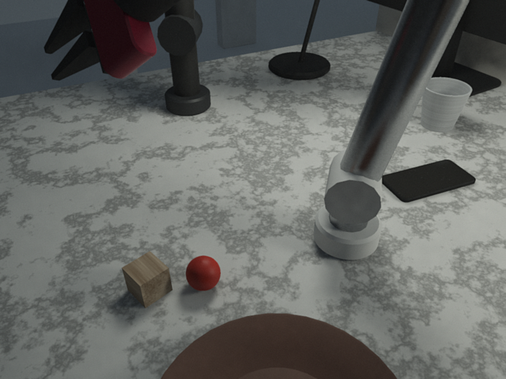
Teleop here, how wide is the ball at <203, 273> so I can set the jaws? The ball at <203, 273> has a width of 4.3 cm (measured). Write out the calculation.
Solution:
True span = 4.3 cm (from the question)
Answer: 4.3 cm
